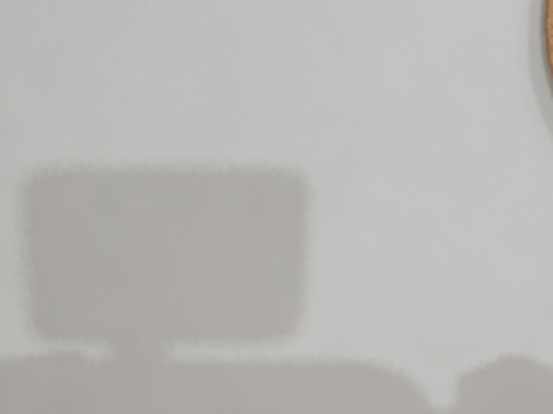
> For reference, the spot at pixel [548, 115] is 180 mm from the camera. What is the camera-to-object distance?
180 mm
